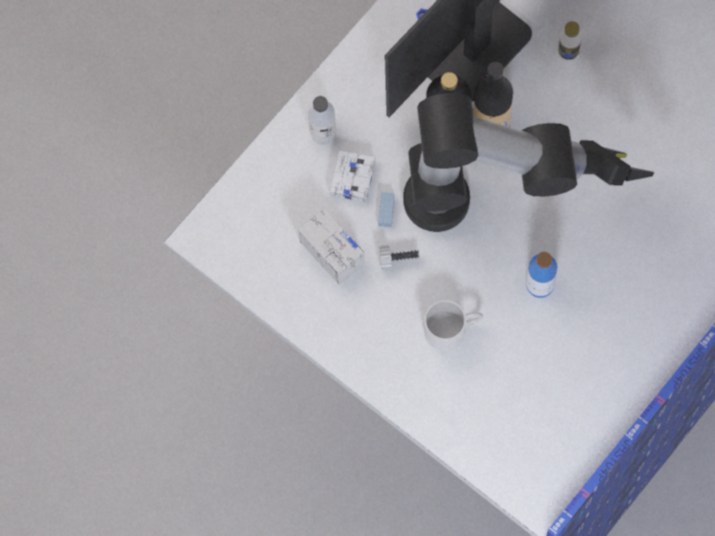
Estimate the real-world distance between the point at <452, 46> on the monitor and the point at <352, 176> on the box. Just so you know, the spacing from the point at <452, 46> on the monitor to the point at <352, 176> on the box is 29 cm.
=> 29 cm
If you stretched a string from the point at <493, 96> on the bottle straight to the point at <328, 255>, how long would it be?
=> 40 cm
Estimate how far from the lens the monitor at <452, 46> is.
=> 438 cm
